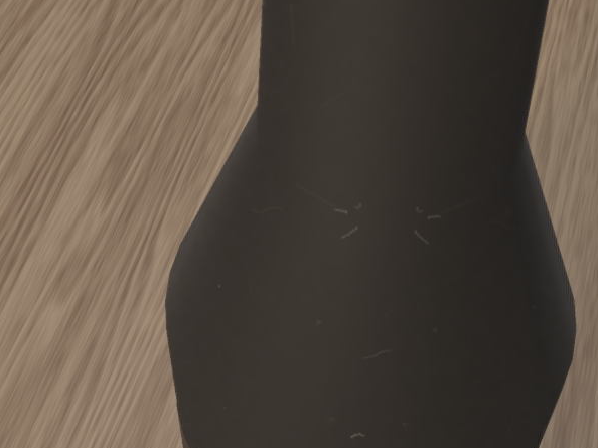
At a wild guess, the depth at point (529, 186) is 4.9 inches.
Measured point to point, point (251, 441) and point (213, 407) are 0.3 inches apart.
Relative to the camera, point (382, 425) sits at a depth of 5.9 inches.
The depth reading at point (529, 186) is 5.6 inches.
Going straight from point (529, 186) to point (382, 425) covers 1.4 inches.
